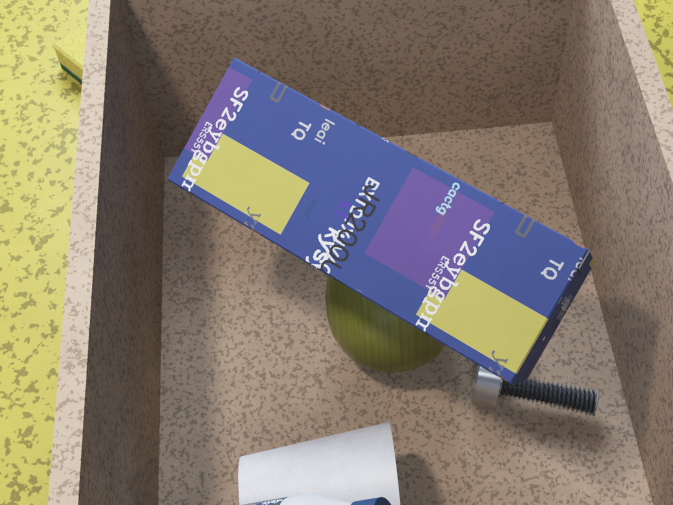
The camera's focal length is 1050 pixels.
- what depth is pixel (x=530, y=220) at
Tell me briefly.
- The distance from the camera to pixel (x=530, y=220) is 484 millimeters.
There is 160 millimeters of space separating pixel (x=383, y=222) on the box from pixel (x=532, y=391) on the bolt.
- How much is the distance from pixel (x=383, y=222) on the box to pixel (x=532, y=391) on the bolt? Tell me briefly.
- From pixel (x=383, y=222) on the box to pixel (x=532, y=391) on the bolt it is 160 millimeters.
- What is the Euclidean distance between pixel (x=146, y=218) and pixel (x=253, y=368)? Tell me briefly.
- Taking depth into account, pixel (x=146, y=218) and pixel (x=253, y=368) are 110 millimeters apart.
